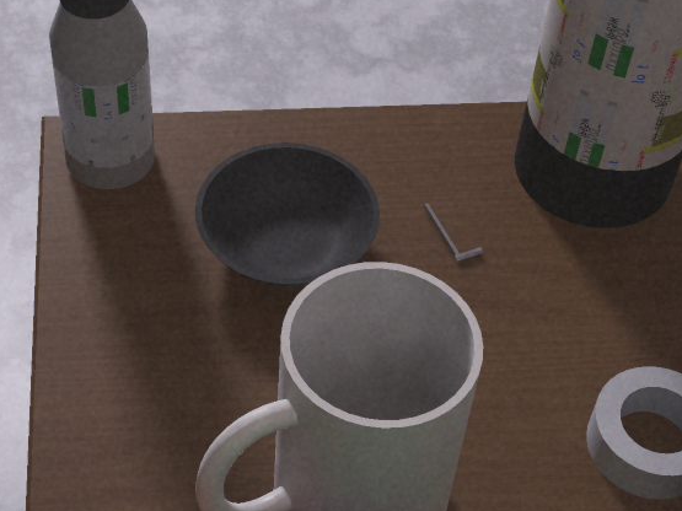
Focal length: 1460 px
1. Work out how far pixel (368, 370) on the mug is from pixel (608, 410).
103 mm
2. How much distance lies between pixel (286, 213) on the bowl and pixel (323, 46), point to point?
1203 mm
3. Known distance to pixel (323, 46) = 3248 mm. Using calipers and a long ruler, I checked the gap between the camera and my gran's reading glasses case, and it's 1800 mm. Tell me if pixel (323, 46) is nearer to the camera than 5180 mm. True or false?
true
